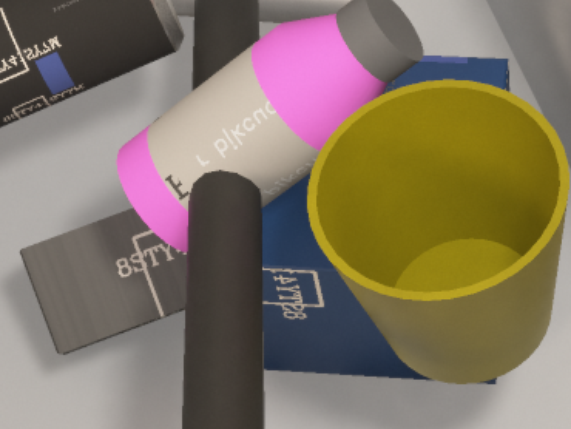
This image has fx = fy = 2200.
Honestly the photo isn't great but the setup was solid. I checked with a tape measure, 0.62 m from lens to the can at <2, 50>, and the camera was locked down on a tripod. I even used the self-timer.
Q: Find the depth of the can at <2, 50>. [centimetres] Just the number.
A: 62
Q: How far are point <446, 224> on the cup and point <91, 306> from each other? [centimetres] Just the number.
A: 11.6
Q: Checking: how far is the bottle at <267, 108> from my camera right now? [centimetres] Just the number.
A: 57.1
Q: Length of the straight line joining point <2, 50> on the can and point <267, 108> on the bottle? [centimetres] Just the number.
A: 9.1
